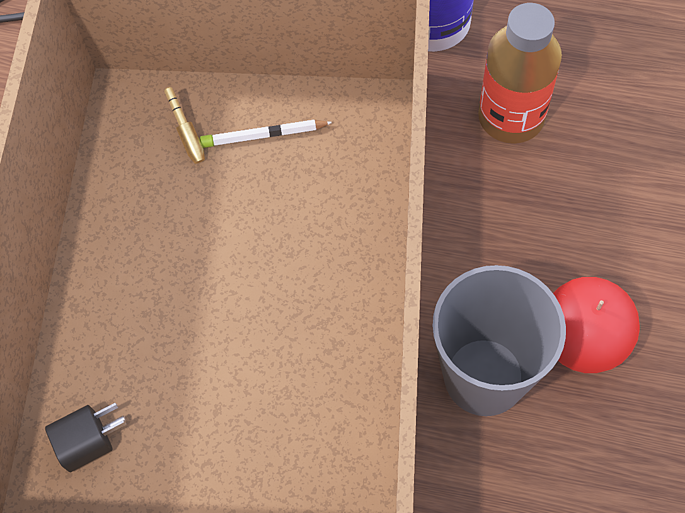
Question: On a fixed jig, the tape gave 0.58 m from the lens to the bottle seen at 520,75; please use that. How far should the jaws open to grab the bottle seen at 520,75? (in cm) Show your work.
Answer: Distance = 58.0 cm (given)
Edges: (485, 67), (555, 78)
Size in pixels = sqrt((555 - 485)**2 + (78 - 67)**2) = 71 px
Focal length ~ 1000 px
Physical size = distance * size in pixels / focal length = 58.0 * 71 / 1000 = 4.1 cm
